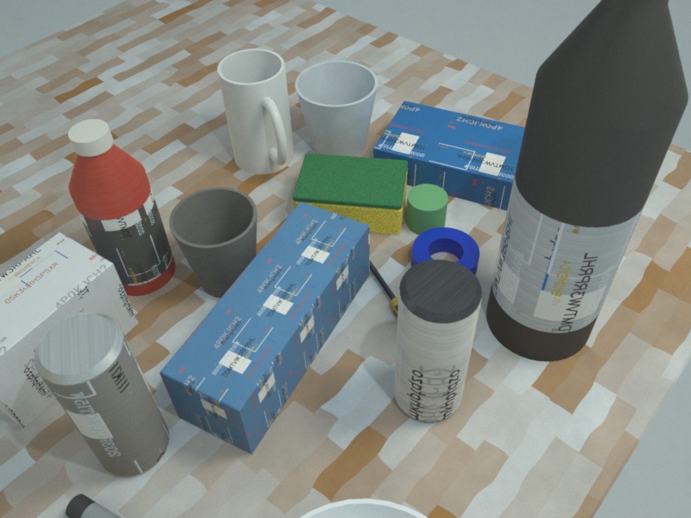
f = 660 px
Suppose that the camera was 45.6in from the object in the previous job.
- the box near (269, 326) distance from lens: 19.2in.
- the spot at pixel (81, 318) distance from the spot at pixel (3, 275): 5.7in.
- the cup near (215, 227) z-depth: 23.6in.
